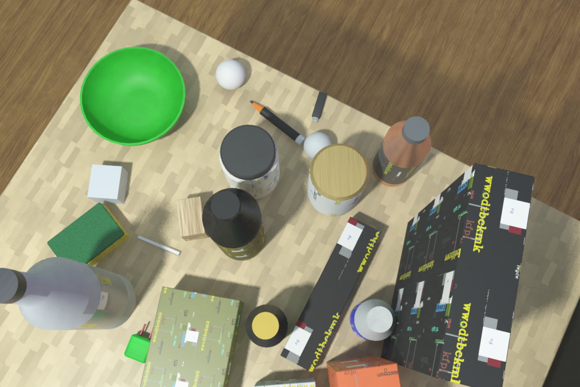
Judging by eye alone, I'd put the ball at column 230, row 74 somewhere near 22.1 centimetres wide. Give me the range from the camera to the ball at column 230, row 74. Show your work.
Actual size ≈ 4.1 cm
Opposite edges: (215, 74), (244, 74)
Size in the image = 244 − 215 = 29 px
Focal length ≈ 580 px
Distance = focal length × actual size / size in the image = 580 × 4.1 / 29 = 82.0 cm
